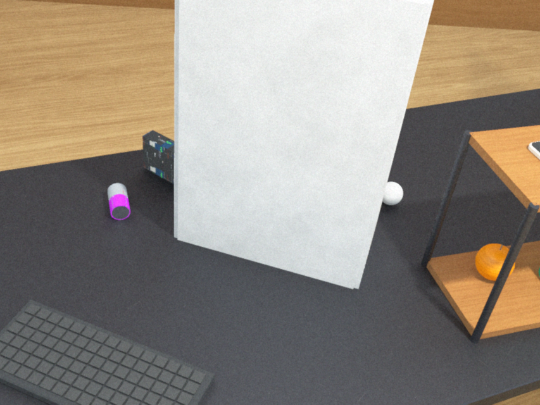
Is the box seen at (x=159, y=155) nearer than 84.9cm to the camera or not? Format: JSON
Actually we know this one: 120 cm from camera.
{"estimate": false}
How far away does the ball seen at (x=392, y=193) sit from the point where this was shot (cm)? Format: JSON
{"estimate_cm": 120}
